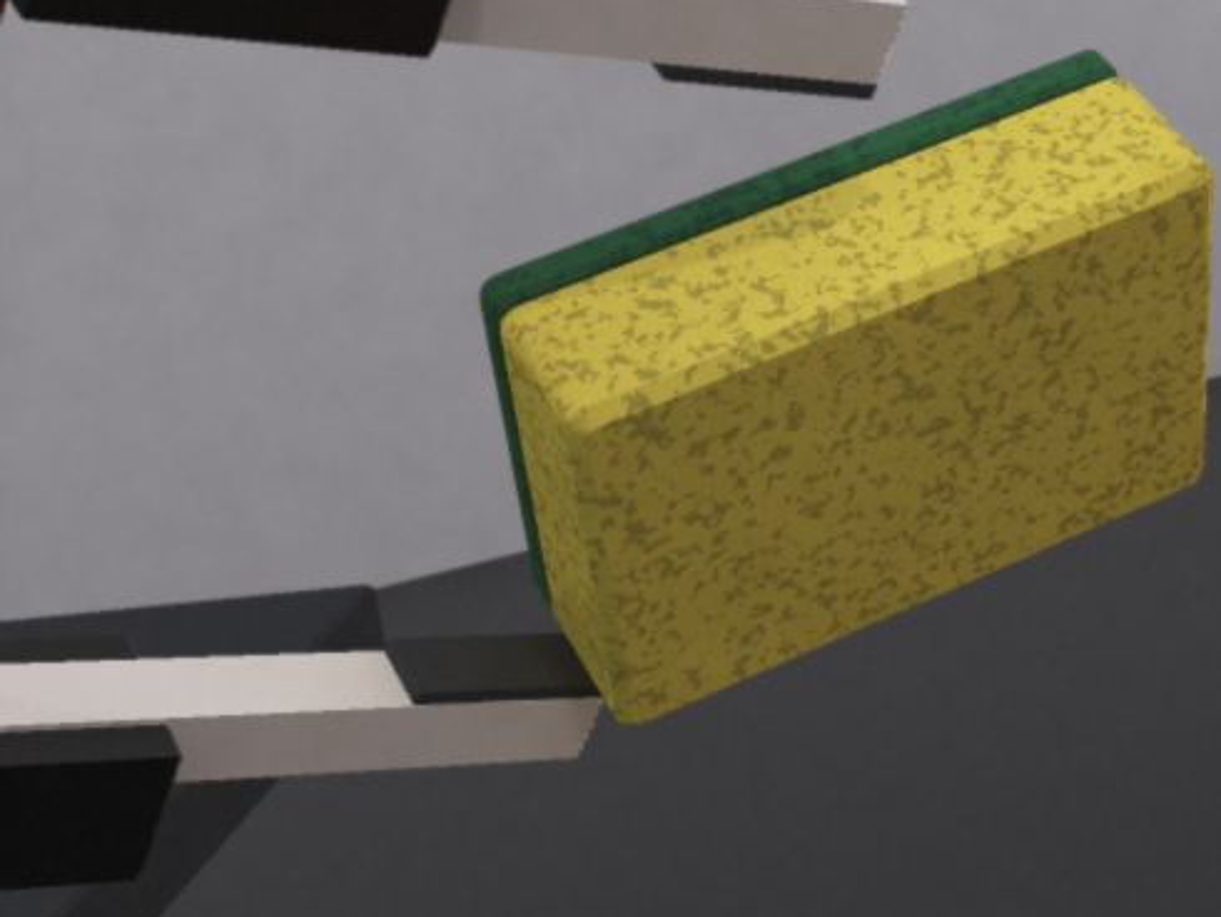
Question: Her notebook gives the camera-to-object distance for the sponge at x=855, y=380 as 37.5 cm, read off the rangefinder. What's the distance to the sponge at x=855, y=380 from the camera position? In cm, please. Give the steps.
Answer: Depth = 37.5 cm (given)
No estimate is needed, so the answer is 37.5 cm.
